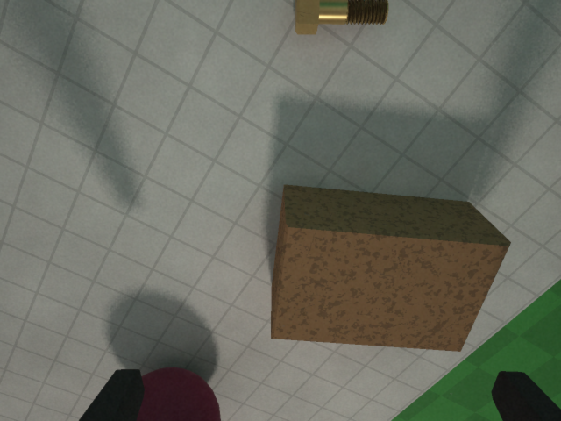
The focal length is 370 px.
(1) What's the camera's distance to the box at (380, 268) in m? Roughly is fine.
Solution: 0.11 m
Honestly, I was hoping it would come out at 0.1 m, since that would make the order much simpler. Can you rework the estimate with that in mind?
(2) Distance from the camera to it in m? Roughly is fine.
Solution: 0.11 m
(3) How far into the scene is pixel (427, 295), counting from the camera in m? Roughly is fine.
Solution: 0.11 m
